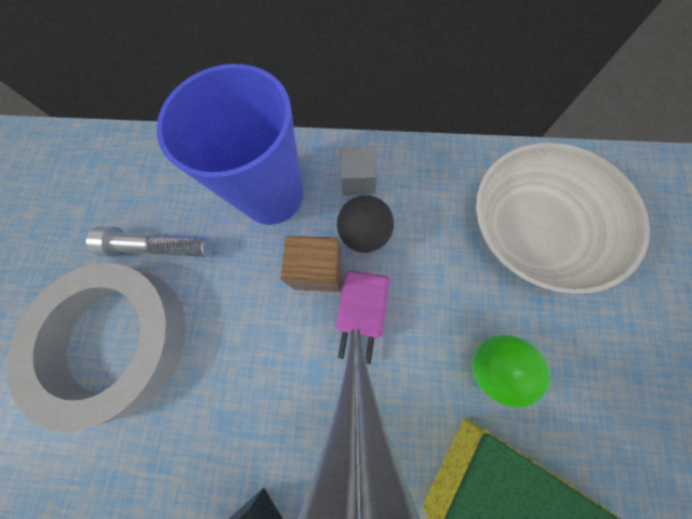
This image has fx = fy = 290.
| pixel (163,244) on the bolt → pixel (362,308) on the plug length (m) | 0.16 |
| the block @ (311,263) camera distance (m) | 0.186 |
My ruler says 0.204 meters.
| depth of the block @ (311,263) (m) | 0.204 |
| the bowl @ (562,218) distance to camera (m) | 0.248 |
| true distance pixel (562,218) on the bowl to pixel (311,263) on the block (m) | 0.219 |
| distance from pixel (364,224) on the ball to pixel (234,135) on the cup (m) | 0.13 |
